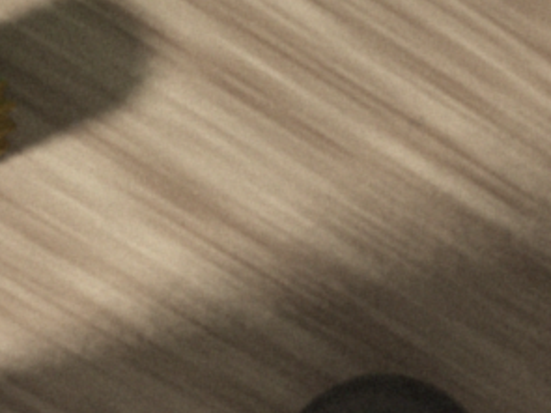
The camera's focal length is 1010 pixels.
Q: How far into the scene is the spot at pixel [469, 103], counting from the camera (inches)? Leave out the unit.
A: 7.6
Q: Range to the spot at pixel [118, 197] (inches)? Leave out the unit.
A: 7.9
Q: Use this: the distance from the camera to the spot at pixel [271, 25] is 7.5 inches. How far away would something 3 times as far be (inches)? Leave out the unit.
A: 22.5
